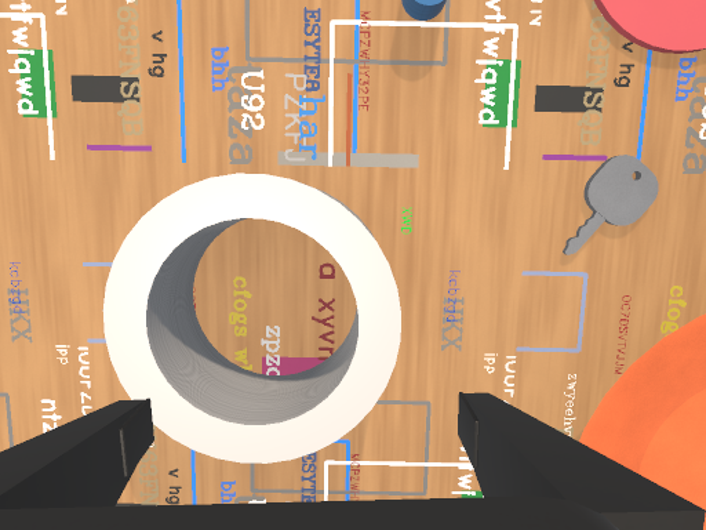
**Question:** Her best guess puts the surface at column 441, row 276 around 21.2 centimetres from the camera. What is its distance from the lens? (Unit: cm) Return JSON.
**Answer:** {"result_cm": 20.8}

